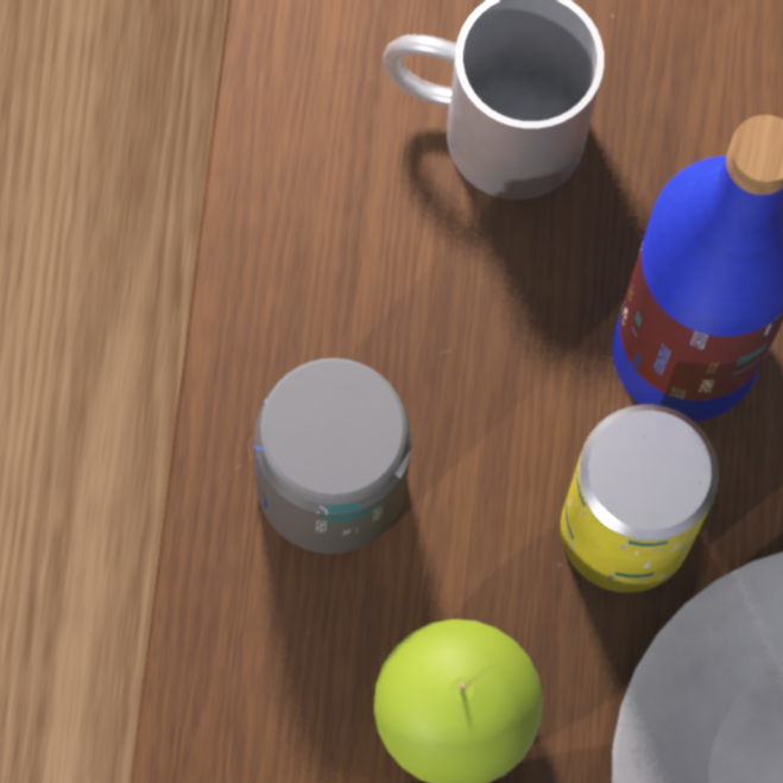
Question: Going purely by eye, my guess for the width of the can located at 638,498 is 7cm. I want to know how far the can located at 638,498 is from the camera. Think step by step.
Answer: Real size ≈ 6.3 cm
Endpoints: (574, 477), (702, 520)
Size in pixels = sqrt((702 - 574)^2 + (520 - 477)^2) = 135 px
Focal length ≈ 3410 px
Distance from the camera = focal length * real size / size in pixels = 3410 * 6.3 / 135 = 159.1 cm
